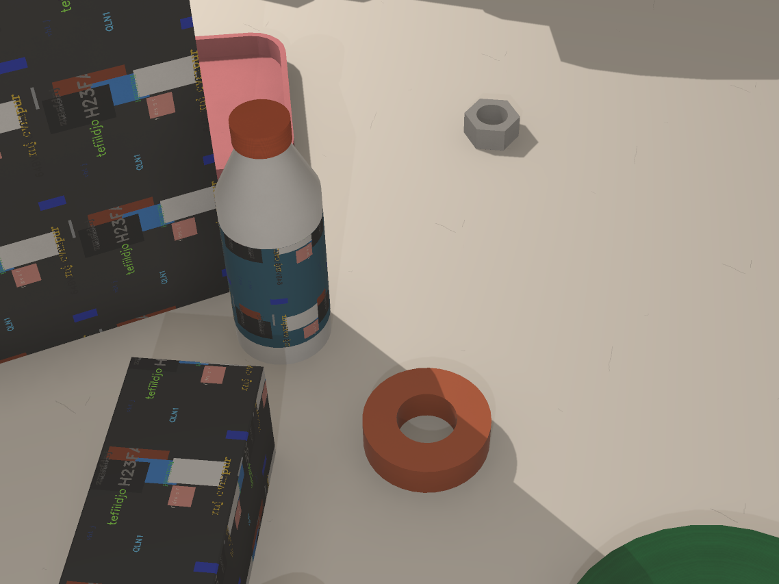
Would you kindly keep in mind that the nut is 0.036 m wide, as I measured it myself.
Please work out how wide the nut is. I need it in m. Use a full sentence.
In reality, the nut is 0.036 m wide.
